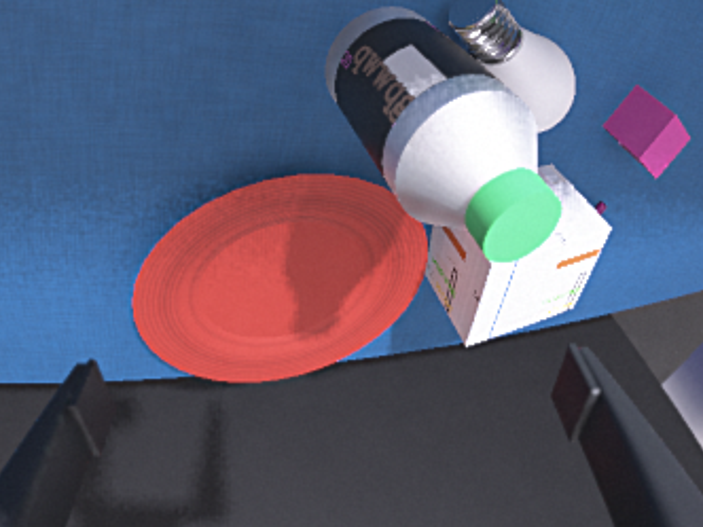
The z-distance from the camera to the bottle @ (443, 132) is 16cm.
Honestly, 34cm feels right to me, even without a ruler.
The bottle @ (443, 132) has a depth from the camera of 16cm.
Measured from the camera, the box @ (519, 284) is 29cm away.
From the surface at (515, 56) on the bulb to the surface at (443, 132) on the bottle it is 8cm.
